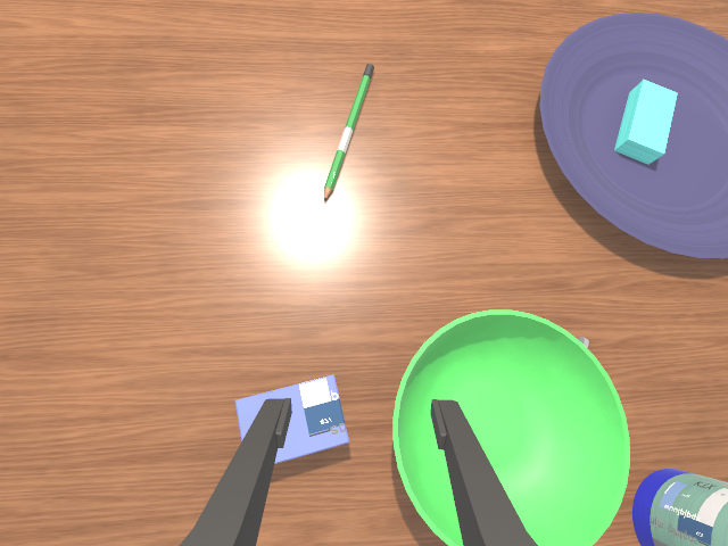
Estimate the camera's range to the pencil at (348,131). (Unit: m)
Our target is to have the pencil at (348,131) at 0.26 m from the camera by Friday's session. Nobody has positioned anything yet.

0.309 m

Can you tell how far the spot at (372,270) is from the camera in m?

0.287 m

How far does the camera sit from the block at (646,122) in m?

0.319 m

